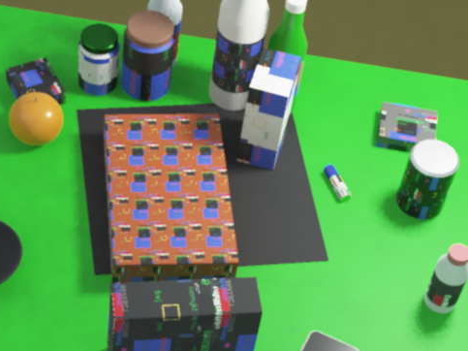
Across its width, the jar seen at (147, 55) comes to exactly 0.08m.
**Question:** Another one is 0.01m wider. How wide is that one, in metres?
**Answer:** 0.09m

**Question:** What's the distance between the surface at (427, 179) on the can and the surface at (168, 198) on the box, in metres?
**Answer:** 0.4m

